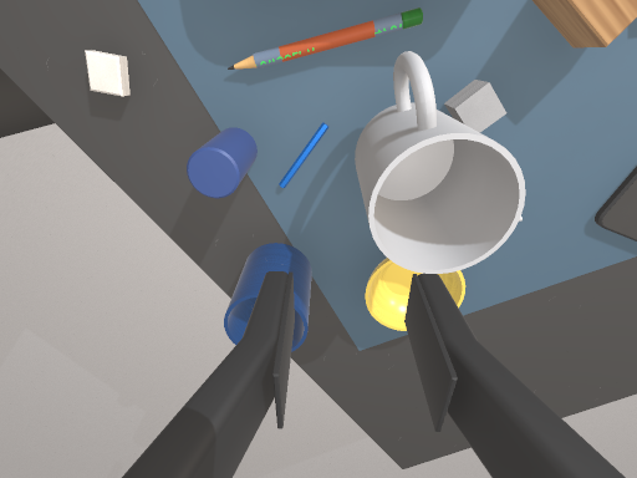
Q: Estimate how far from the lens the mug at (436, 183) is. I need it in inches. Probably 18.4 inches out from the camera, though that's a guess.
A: Its depth is about 11.3 inches.
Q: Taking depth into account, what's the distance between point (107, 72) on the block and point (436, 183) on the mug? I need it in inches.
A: approx 10.4 inches
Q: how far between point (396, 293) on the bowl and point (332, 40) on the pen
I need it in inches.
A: It comes to 9.1 inches.
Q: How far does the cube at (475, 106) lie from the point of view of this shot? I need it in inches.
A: Its depth is about 9.3 inches.
